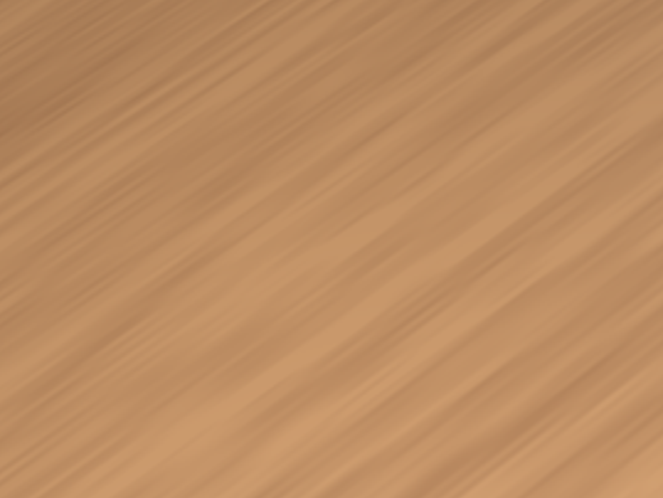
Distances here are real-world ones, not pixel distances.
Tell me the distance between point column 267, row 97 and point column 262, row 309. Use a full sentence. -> A straight line from point column 267, row 97 to point column 262, row 309 would be 8 cm long.
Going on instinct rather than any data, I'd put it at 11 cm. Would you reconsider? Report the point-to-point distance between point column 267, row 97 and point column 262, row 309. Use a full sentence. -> A straight line from point column 267, row 97 to point column 262, row 309 would be 8 cm long.
